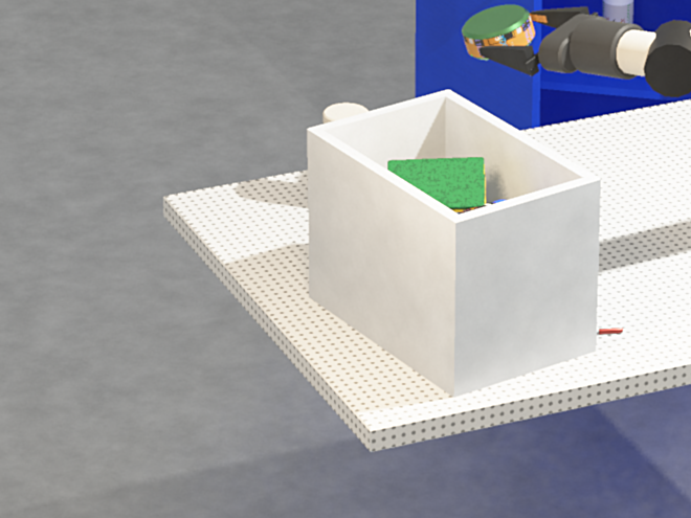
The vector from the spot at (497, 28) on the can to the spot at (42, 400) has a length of 1.4m.
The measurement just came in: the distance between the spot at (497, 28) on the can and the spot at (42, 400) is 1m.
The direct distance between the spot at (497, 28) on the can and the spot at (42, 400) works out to 1m.
